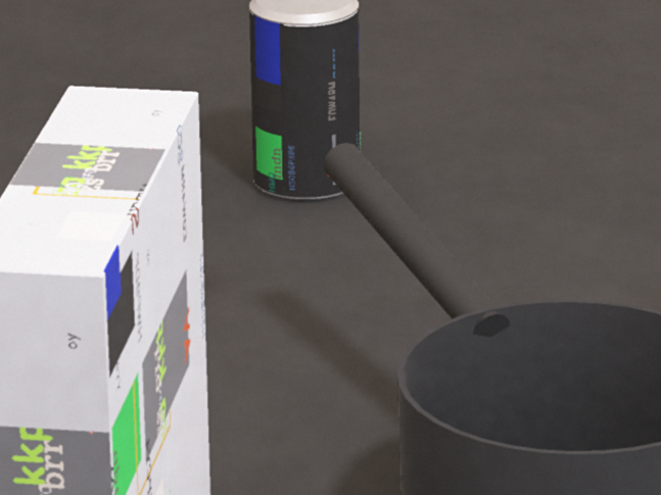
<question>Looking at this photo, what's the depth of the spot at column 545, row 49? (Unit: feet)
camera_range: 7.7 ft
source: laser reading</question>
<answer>7.7 ft</answer>
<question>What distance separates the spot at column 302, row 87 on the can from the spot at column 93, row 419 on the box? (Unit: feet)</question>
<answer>2.5 ft</answer>
